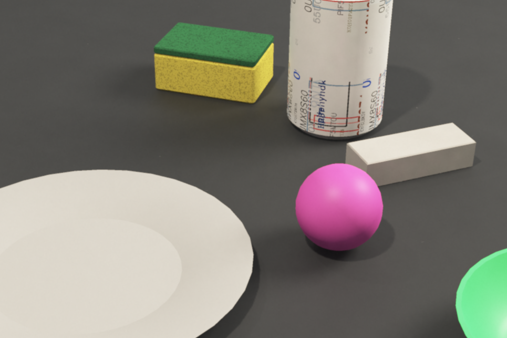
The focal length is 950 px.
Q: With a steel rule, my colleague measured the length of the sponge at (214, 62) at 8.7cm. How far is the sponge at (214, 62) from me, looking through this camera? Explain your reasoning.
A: Real span ≈ 8.7 cm, as given
Opposite edges: (154, 54), (272, 70)
Apparent span = √((272 − 154)² + (70 − 54)²) = 119 px
Depth = focal length × real span / apparent span = 950 × 8.7 / 119 = 69.5 cm
